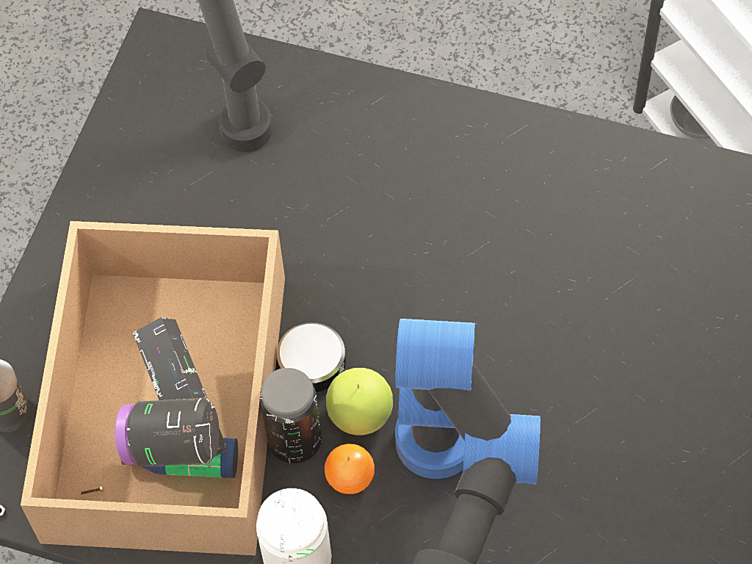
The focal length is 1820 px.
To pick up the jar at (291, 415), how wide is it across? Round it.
Edge to edge, the jar at (291, 415) spans 6 cm.

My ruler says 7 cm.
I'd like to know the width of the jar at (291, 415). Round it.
Edge to edge, the jar at (291, 415) spans 7 cm.

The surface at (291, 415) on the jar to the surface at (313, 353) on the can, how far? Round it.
A straight line from the surface at (291, 415) on the jar to the surface at (313, 353) on the can would be 18 cm long.

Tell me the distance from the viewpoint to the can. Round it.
The can has a depth from the camera of 249 cm.

